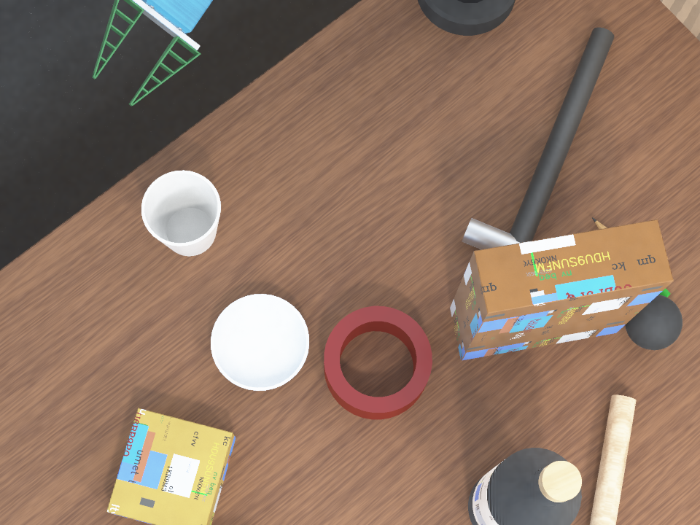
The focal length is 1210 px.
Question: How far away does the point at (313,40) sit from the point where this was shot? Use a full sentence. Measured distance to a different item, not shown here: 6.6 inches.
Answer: The z-distance from the camera to the point at (313,40) is 52.6 inches.

